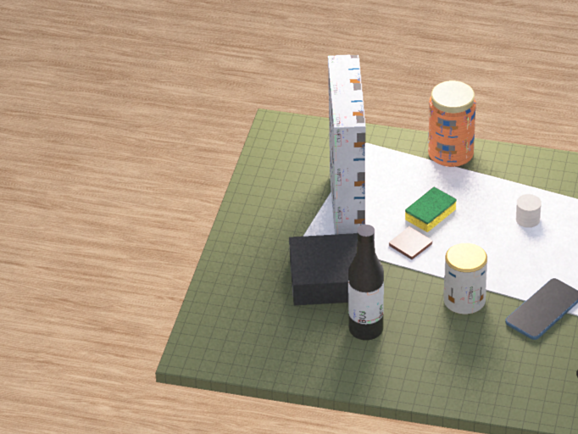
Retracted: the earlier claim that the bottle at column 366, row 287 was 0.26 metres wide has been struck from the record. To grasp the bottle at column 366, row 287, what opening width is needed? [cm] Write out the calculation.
Distance from the camera ≈ 373.4 cm
Endpoints: (348, 282), (383, 282)
Size in pixels = 383 - 348 = 35 px
Focal length ≈ 2210 px
True size = distance from the camera * size in pixels / focal length = 373.4 * 35 / 2210 = 5.9 cm
